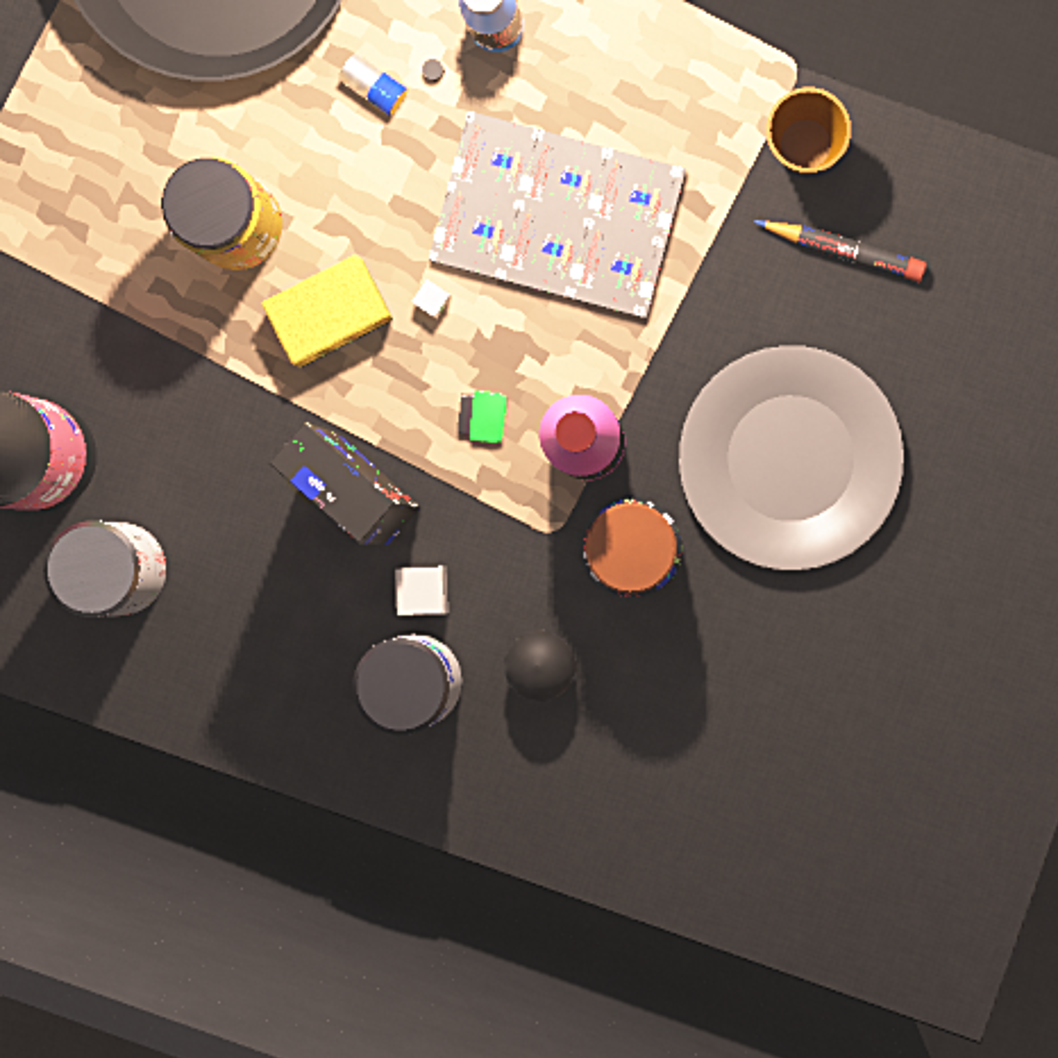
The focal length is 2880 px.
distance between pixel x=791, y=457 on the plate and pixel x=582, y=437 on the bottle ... 0.8 feet
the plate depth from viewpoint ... 7.6 feet
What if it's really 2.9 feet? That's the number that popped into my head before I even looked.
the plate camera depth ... 7.6 feet
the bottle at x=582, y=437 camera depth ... 7 feet
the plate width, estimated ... 0.6 feet
